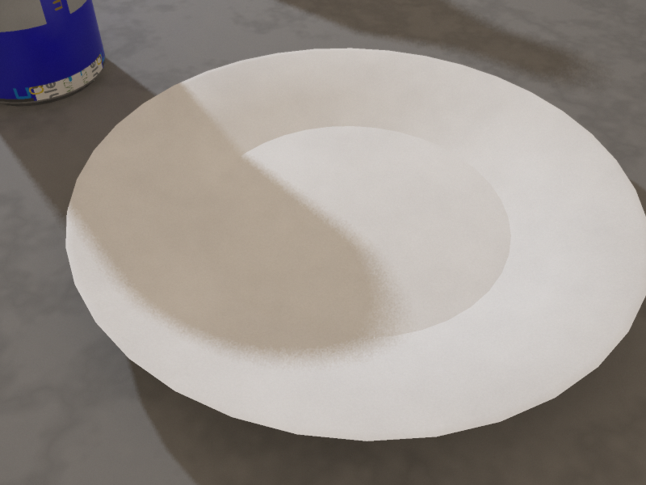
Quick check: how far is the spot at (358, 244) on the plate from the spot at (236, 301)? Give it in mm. That's roughly 56 millimetres.
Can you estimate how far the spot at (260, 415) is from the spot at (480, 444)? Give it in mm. roughly 71 millimetres
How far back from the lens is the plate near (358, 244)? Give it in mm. Depth: 265 millimetres.
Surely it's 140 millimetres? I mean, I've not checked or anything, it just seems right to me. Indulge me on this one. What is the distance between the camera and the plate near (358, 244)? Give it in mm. The camera is 265 millimetres from the plate near (358, 244).
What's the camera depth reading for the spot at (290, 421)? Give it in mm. It's about 189 millimetres away.
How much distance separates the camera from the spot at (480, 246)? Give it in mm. That's 265 millimetres.
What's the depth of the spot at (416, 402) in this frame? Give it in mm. The spot at (416, 402) sits about 199 millimetres away.
